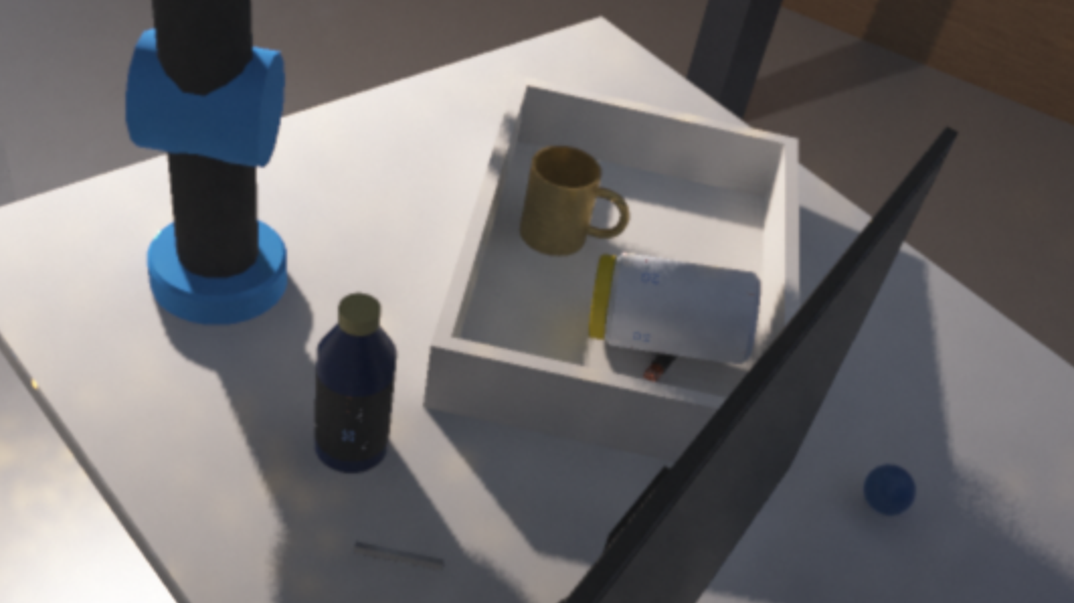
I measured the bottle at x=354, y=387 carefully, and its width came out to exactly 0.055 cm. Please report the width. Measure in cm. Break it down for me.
0.055 cm can't be right, so I'll go by the picture.
Distance: about 83.3 cm
Endpoints: (315, 382), (392, 384)
Span in the image = sqrt((392 - 315)^2 + (384 - 382)^2) = 77 px
Focal length: about 1150 px
Physical span = distance * span in the image / focal length = 83.3 * 77 / 1150 = 5.6 cm
